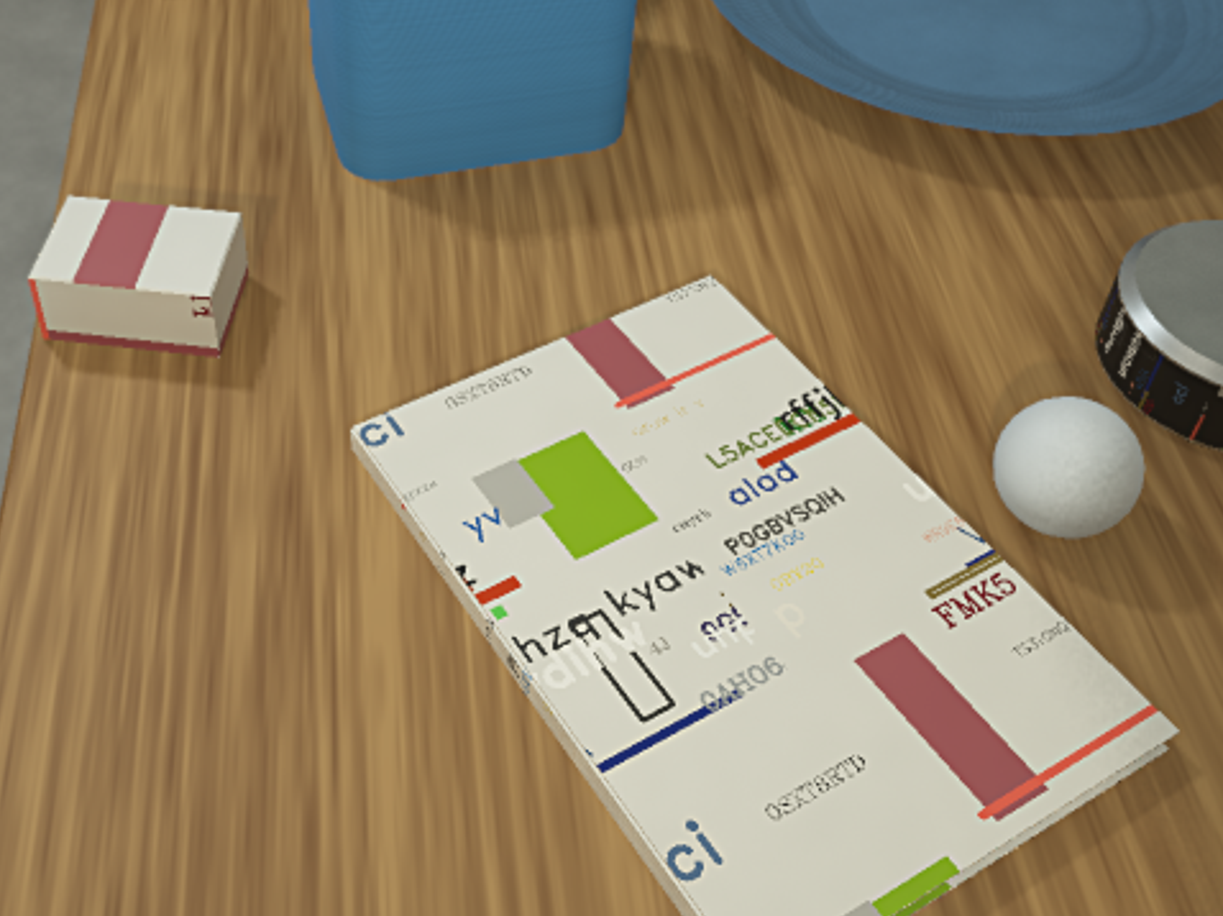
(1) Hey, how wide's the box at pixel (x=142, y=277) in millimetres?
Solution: 49 millimeters.
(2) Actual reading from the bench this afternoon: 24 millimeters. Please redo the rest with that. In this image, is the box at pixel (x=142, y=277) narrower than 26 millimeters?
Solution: Yes.
